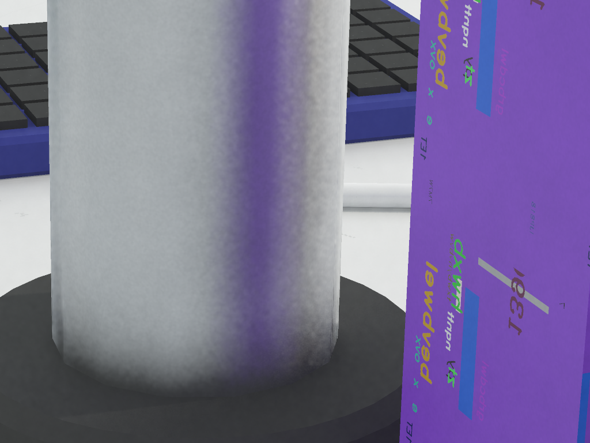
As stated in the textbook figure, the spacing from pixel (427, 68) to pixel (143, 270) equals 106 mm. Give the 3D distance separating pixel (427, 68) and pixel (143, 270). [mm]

106 mm

